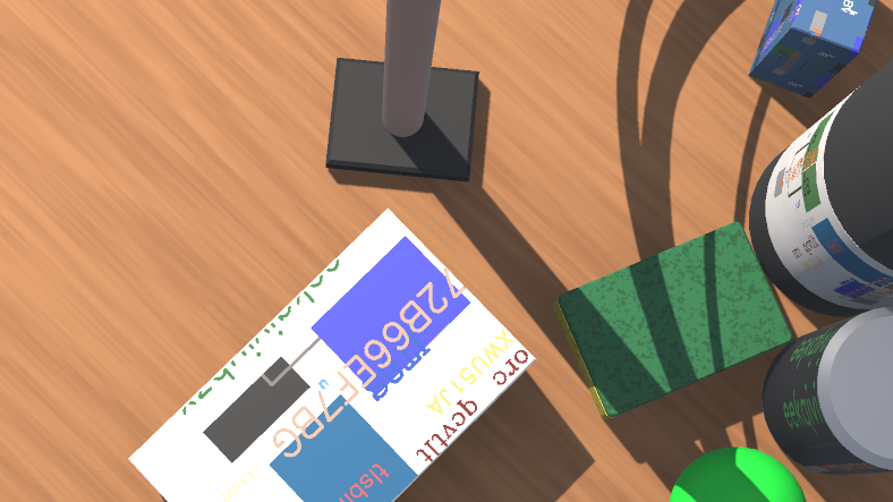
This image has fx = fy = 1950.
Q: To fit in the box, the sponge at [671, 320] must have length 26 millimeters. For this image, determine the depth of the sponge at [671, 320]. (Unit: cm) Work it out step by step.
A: True size ≈ 9.5 cm
Opposite edges: (577, 360), (766, 279)
Size in pixels = √((766 − 577)² + (360 − 279)²) = 206 px
Depth = focal length × true size / size in pixels = 1950 × 9.5 / 206 = 89.9 cm
